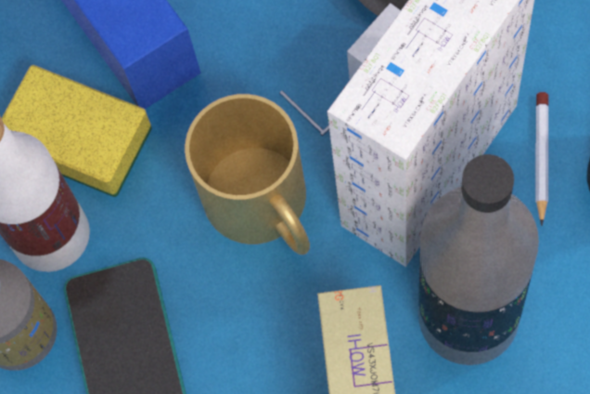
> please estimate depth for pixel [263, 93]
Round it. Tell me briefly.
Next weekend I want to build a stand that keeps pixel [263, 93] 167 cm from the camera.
Roughly 127 cm from the viewpoint.
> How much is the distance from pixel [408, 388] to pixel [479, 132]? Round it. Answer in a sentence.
I'd say 20 cm.
